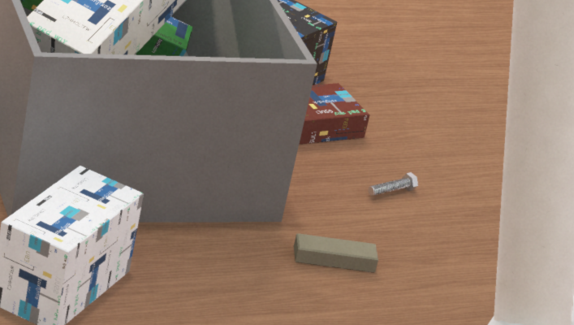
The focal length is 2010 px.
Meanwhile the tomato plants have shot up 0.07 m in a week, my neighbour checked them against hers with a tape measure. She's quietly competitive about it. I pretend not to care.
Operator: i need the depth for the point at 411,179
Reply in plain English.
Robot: The scene depth at the point at 411,179 is 1.98 m.
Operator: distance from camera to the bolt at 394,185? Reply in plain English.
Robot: The bolt at 394,185 has a depth from the camera of 1.97 m.
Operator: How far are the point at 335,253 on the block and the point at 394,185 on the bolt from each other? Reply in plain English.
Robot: Going straight from the point at 335,253 on the block to the point at 394,185 on the bolt covers 0.16 m.
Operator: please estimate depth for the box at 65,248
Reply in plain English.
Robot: The distance from the camera to the box at 65,248 is 1.63 m.
